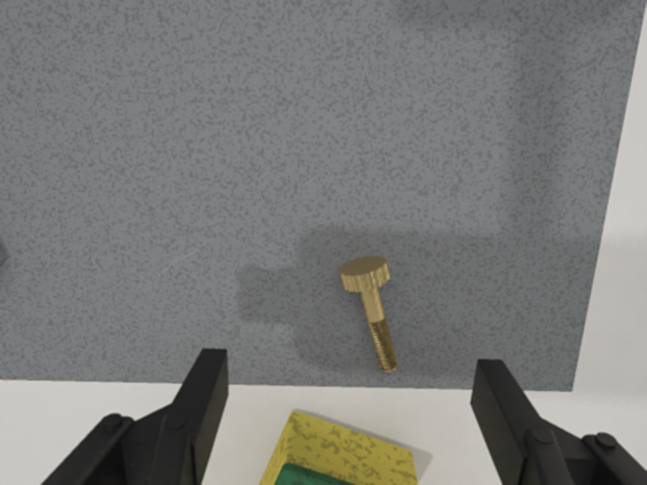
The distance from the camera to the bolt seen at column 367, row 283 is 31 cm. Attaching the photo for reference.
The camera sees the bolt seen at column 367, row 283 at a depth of 31 cm.
